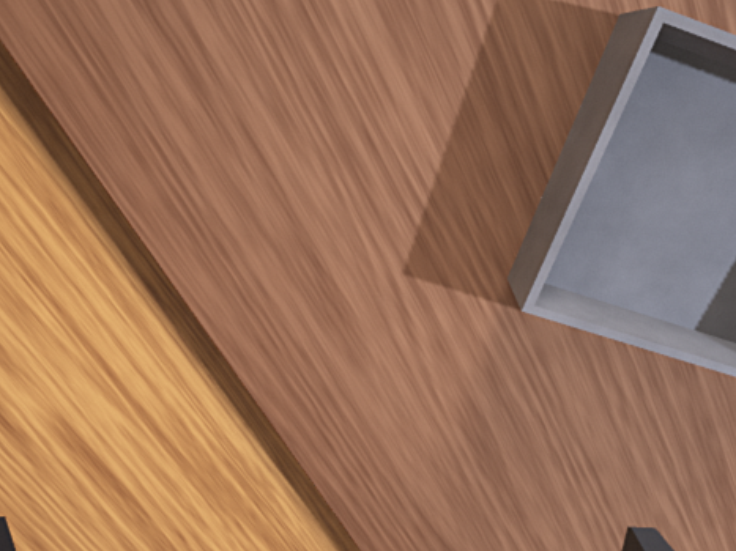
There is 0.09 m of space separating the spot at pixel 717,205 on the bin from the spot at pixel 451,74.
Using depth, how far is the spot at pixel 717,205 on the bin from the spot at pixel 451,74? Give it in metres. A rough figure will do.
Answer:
0.09 m
